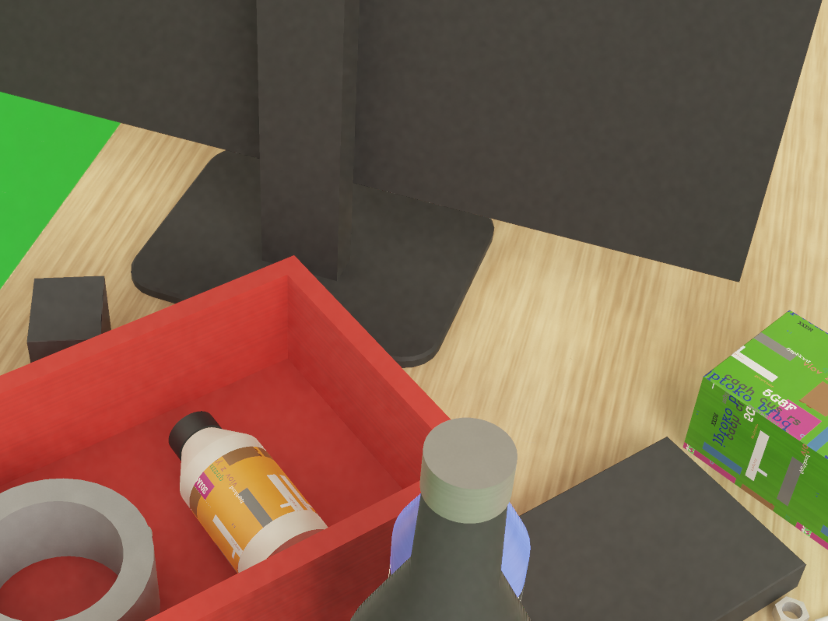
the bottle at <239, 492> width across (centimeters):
5
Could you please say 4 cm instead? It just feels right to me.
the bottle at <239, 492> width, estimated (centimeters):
5
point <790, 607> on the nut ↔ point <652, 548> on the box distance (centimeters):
8
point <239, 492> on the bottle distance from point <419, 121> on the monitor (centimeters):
26
